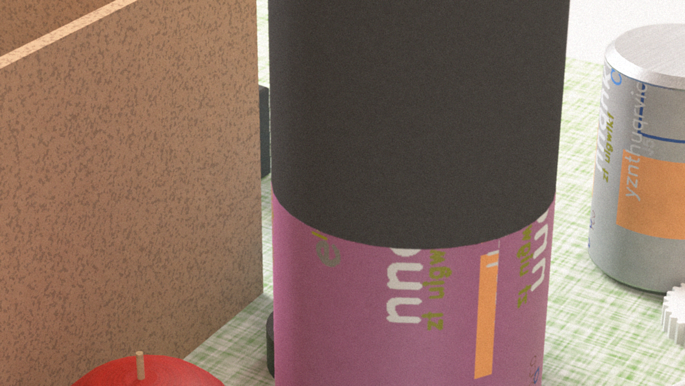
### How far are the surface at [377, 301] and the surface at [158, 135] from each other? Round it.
about 19 centimetres

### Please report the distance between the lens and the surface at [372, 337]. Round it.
about 45 centimetres

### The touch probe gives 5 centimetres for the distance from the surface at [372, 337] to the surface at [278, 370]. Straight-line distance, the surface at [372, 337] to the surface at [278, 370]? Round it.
5 centimetres

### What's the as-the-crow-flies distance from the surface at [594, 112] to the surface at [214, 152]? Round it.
about 31 centimetres

